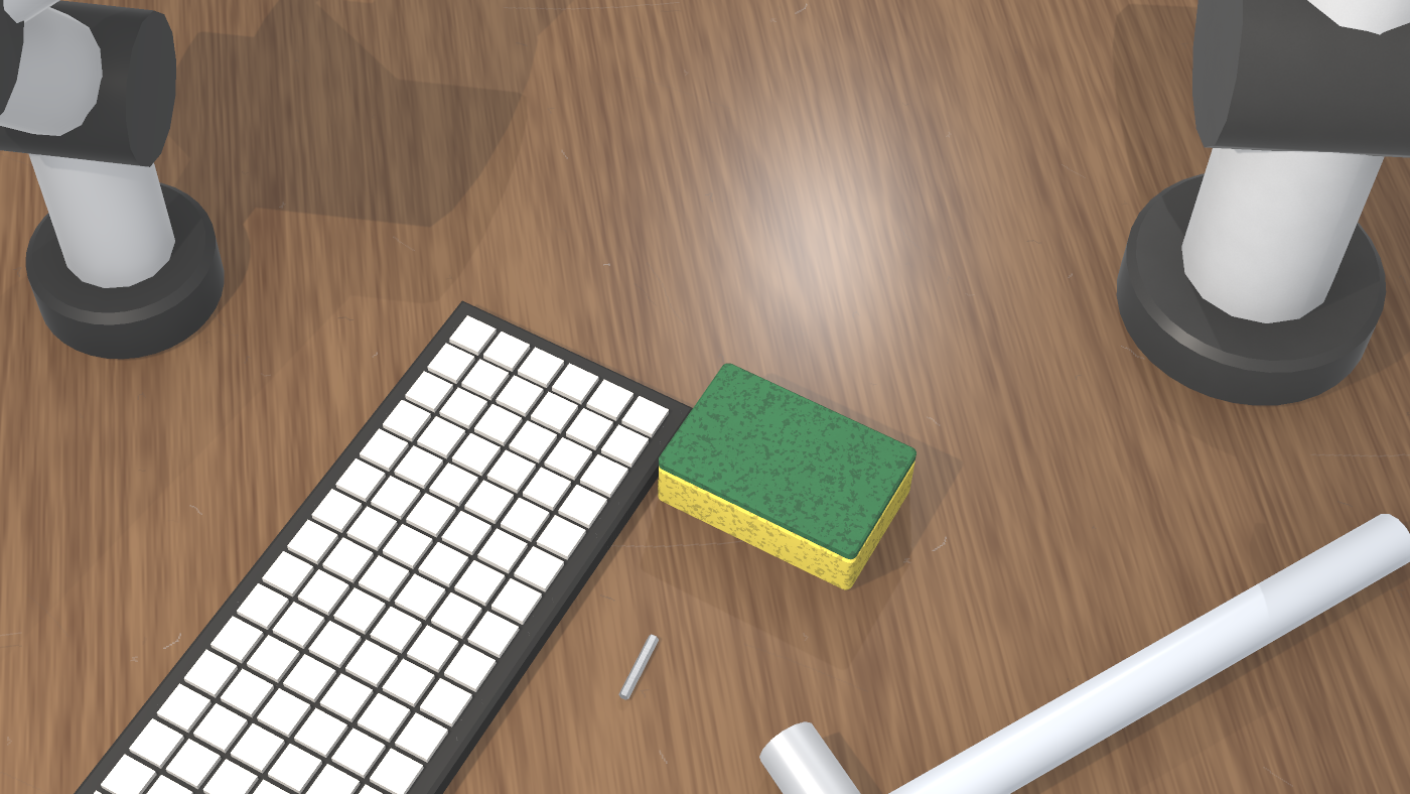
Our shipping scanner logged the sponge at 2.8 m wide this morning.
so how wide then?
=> About 2.8 inches, going by the photo. Is 2.8 m a typo?
